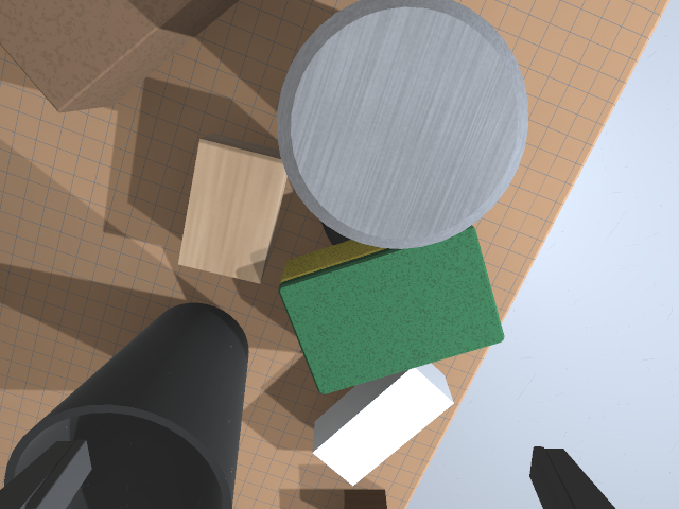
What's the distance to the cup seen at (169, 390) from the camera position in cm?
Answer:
19.5
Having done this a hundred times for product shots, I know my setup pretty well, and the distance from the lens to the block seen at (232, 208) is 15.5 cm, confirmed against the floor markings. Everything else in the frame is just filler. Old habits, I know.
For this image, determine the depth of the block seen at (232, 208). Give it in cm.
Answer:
15.5
